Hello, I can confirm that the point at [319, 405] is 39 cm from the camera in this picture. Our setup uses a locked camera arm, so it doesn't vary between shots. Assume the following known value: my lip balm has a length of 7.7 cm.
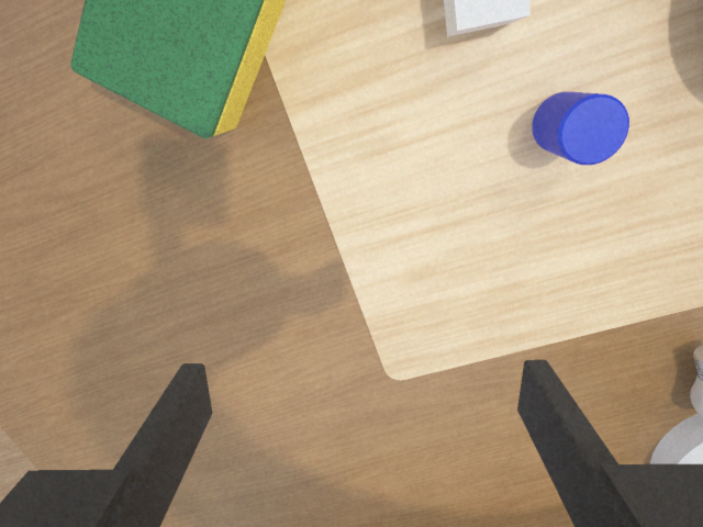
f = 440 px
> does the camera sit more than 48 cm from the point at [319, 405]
no
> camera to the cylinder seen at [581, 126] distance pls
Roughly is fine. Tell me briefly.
Depth: 24 cm.
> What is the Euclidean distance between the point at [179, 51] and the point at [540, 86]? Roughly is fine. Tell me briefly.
22 cm
